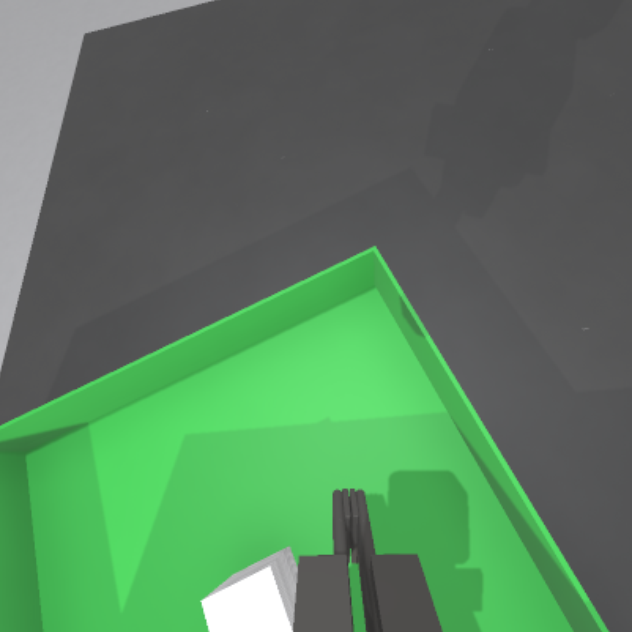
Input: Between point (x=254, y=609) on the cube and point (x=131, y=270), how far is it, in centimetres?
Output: 28.9
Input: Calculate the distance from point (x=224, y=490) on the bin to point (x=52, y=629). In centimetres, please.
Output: 14.4
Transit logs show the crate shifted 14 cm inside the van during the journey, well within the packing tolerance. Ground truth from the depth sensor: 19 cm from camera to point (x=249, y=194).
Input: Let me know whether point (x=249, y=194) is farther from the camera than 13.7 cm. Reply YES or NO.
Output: YES
